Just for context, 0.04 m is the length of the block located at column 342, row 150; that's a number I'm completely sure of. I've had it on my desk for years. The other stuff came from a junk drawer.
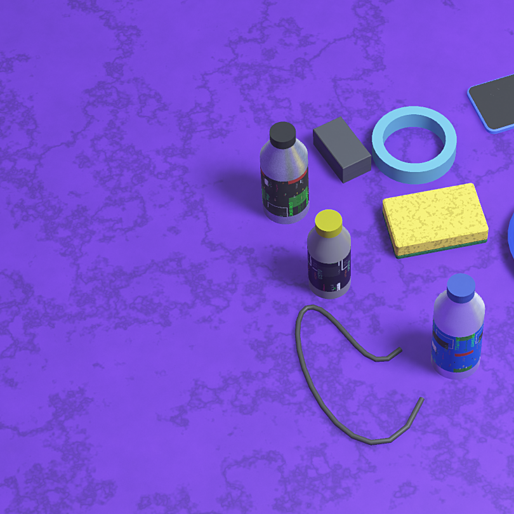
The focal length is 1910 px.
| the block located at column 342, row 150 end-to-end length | 0.04 m |
